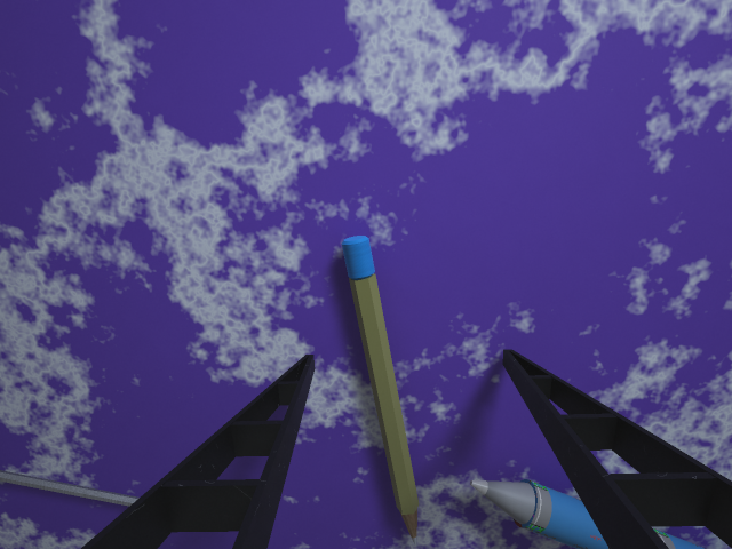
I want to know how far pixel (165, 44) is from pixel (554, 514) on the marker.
That's roughly 0.219 m.

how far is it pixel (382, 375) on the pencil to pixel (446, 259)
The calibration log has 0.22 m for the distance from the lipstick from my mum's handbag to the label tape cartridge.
Around 0.049 m.

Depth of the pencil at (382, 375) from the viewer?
Maybe 0.149 m.

